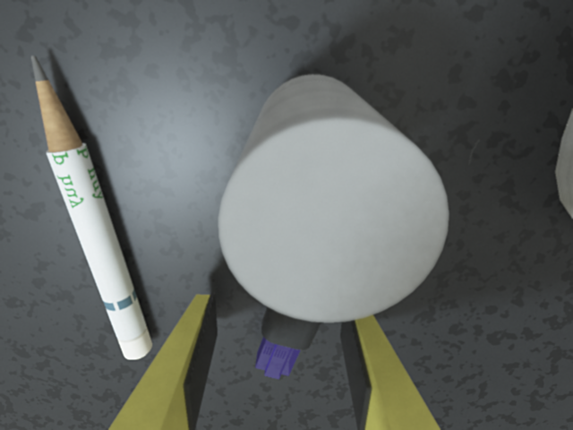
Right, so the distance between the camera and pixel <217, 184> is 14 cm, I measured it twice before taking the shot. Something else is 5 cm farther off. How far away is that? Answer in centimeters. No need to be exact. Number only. 19
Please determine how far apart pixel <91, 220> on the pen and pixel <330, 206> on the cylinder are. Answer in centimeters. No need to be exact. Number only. 11
